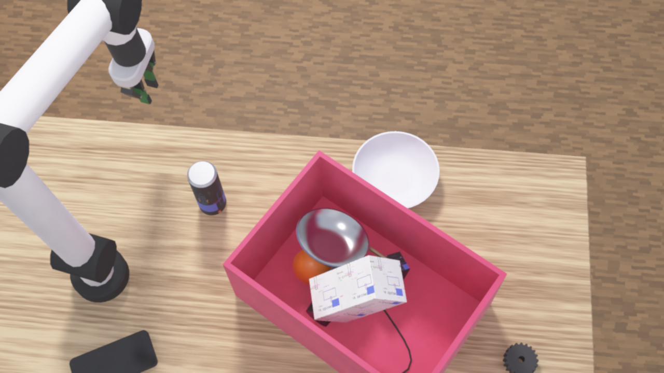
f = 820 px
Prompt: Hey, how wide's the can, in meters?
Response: 0.05

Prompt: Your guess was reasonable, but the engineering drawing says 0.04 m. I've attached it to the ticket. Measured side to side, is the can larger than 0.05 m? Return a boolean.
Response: False

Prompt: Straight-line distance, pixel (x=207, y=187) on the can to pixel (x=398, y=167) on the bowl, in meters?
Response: 0.3

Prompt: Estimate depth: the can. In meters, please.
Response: 1.13

